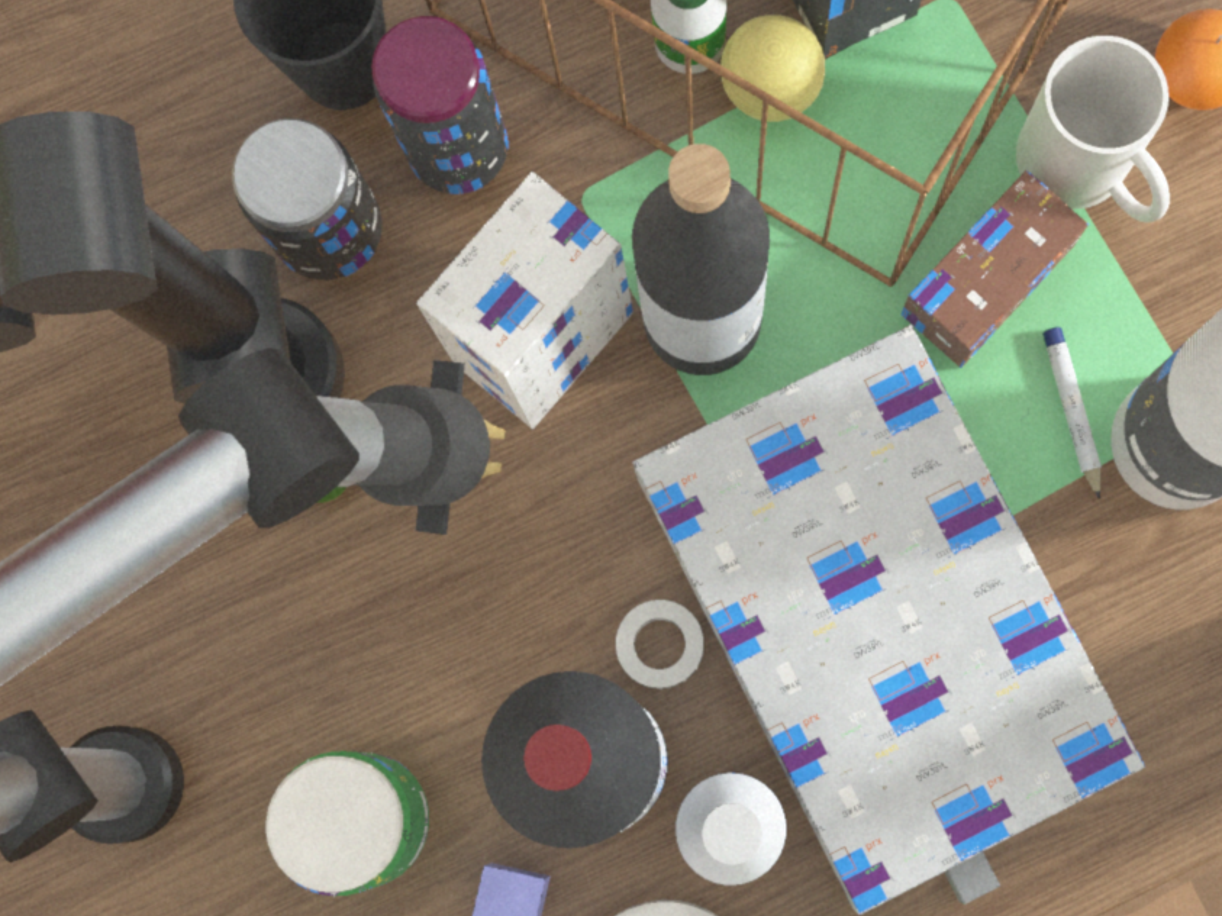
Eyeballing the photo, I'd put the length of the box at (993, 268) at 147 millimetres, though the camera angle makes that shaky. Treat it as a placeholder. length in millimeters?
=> 118 millimetres.
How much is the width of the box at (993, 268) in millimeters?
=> 55 millimetres.
